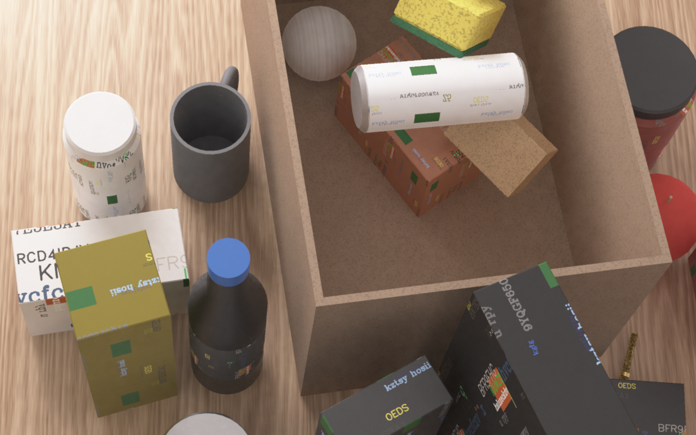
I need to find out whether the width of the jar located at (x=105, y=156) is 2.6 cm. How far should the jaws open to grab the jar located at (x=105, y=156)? About 6 cm.
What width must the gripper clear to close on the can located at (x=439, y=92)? Roughly 5.2 cm.
